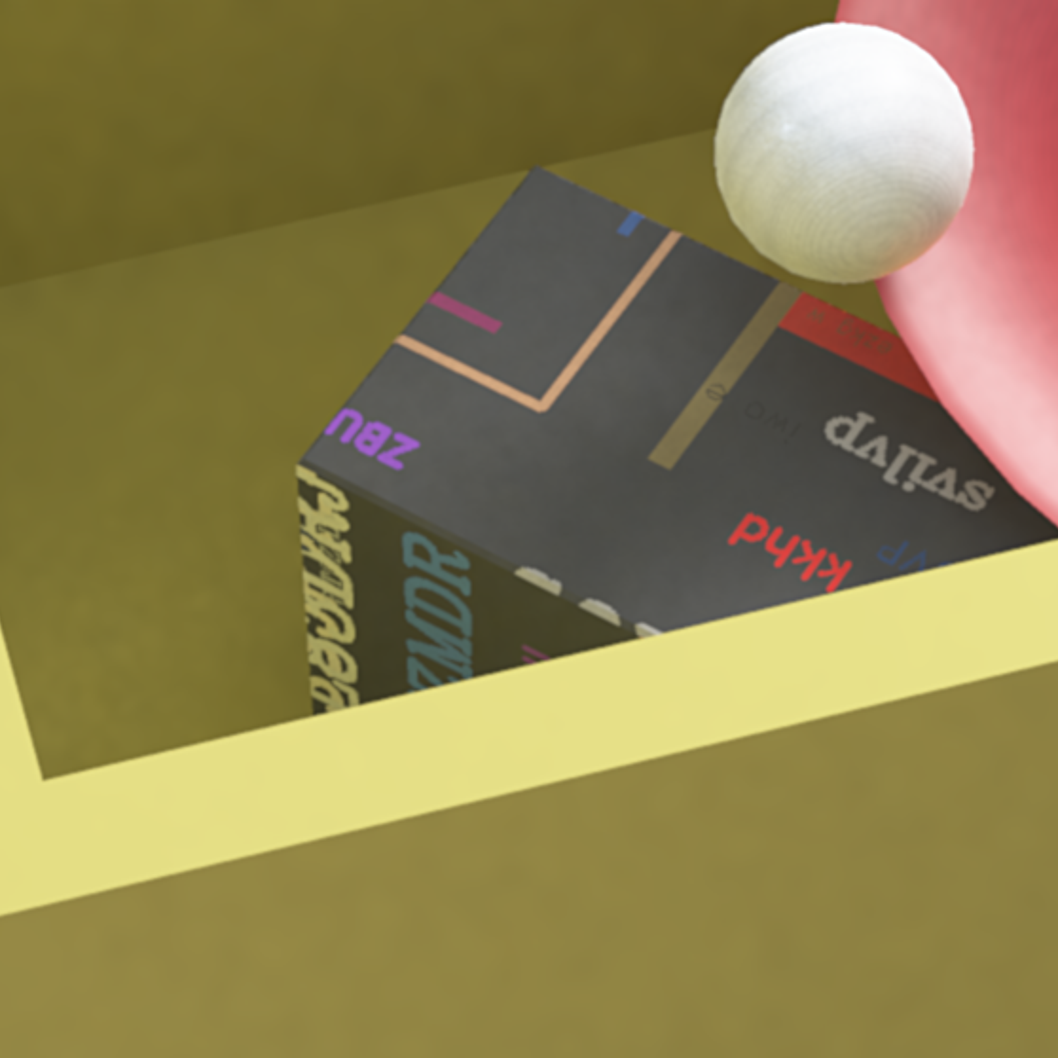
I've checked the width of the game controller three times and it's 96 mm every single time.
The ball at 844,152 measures 32 mm across.
